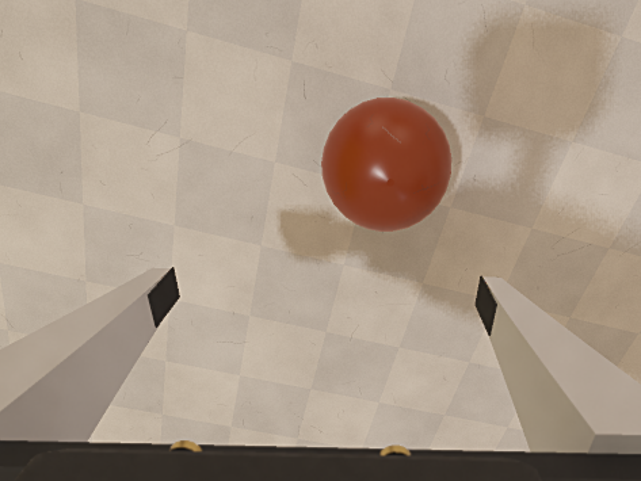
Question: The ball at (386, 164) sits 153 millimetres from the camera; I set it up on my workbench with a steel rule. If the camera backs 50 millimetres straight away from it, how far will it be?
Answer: 203 millimetres

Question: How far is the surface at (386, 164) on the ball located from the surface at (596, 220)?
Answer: 137 millimetres

